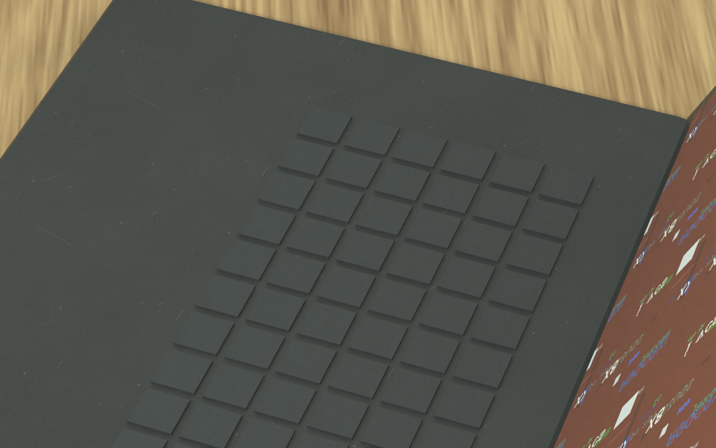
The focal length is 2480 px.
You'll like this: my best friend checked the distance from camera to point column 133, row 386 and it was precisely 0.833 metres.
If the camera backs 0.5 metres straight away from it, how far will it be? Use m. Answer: 1.333
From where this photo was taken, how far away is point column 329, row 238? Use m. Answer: 0.881
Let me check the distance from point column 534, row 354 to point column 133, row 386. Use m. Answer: 0.136
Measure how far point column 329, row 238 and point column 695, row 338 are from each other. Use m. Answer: 0.209
